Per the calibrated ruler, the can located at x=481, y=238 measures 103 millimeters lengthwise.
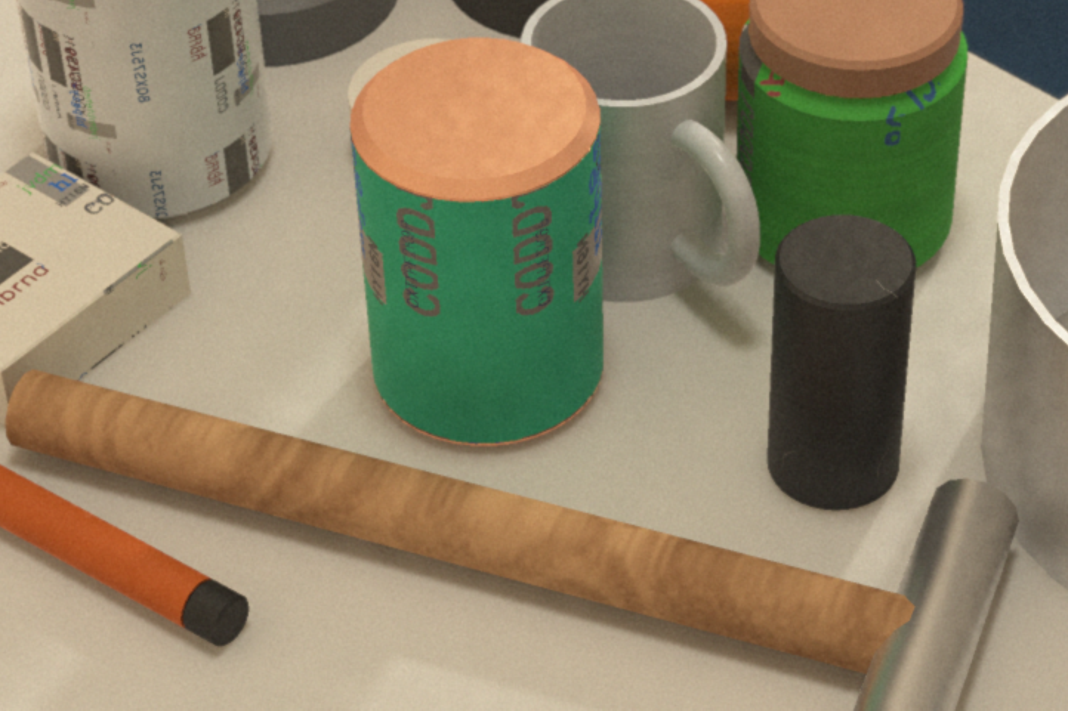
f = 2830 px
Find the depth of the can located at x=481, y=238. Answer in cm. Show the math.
Physical span ≈ 10.3 cm (given)
Opposite edges: (473, 38), (480, 445)
Span in pixels = √((480 - 473)² + (445 - 38)²) = 407 px
Depth = focal length · physical span / span in pixels = 2830 · 10.3 / 407 = 71.6 cm
